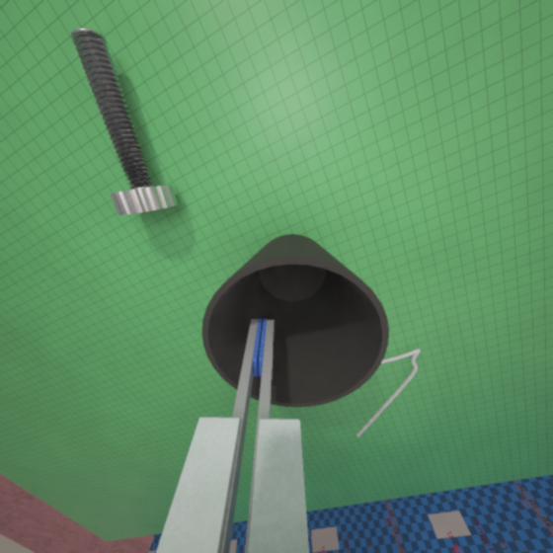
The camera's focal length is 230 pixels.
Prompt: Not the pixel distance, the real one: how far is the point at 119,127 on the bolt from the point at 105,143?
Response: I'd say 3.8 centimetres.

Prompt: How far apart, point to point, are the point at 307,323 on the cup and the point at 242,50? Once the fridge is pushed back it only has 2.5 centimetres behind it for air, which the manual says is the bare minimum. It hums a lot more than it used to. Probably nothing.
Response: It's about 18 centimetres.

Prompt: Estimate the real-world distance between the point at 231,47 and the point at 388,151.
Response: Around 11.6 centimetres, point to point.

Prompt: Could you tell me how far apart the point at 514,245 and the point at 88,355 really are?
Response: The distance is about 40.6 centimetres.

